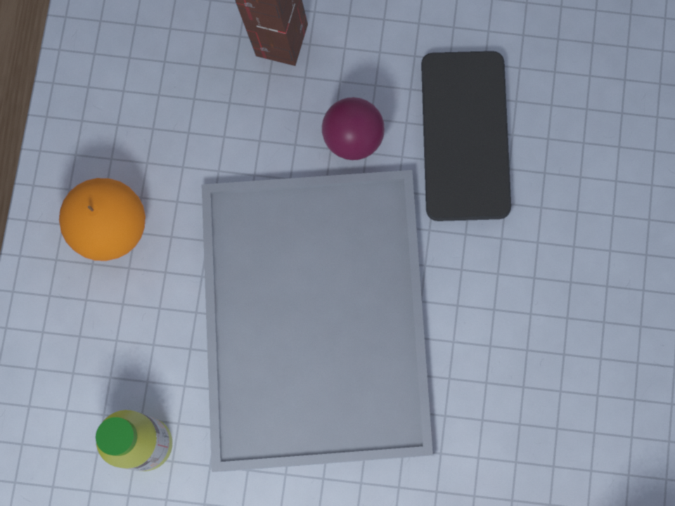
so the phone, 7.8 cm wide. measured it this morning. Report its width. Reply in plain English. According to the information above, 7.8 cm.
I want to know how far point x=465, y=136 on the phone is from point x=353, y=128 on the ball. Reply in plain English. It comes to 11.2 cm.
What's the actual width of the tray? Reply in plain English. 19.2 cm
